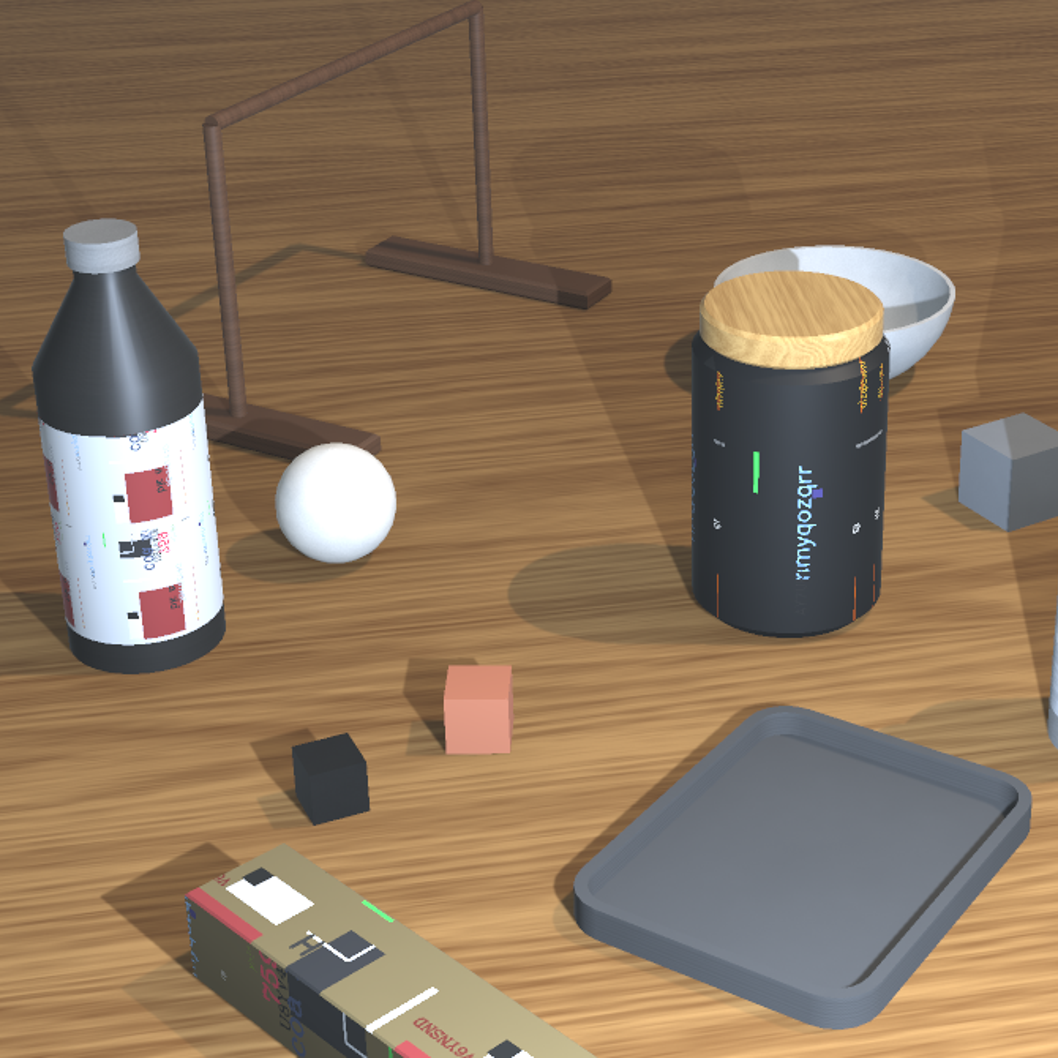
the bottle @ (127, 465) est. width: 2.7 inches.
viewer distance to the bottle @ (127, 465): 38.4 inches.
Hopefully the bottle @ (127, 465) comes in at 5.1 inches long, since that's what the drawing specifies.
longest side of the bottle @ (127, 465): 7.9 inches.
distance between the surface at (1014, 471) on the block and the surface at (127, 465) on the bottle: 16.6 inches.
